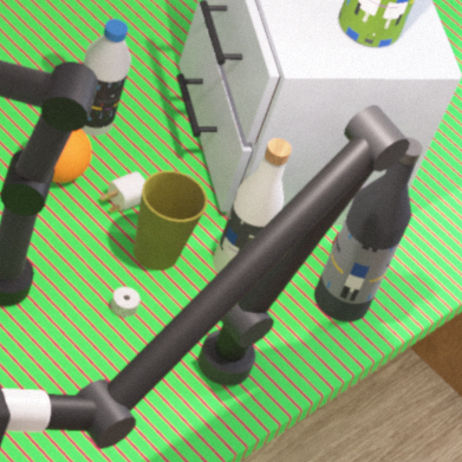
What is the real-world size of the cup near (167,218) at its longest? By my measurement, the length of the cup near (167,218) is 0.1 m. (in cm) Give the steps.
Physical span = 10.0 cm, as given
So the length is 10.0 cm.
